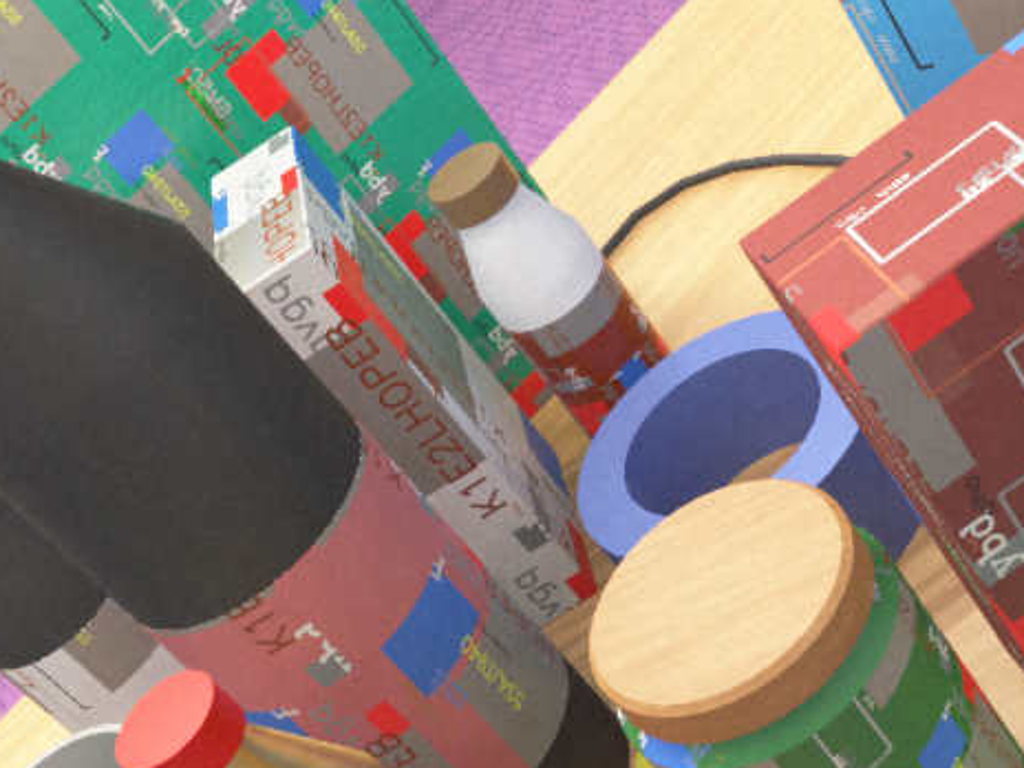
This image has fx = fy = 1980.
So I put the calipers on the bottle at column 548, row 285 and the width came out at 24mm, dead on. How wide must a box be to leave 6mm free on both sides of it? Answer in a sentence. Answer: Going by the figure you gave, it's 36mm.
